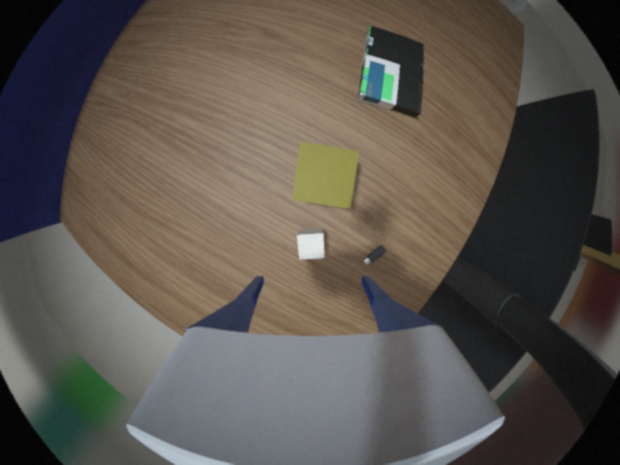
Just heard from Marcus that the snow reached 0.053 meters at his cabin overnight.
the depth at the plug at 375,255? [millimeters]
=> Along the camera's viewing axis, the plug at 375,255 is 280 millimeters out.
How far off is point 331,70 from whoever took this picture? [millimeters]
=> The z-distance from the camera to point 331,70 is 228 millimeters.
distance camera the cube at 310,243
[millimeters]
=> The camera is separated from the cube at 310,243 by 253 millimeters.
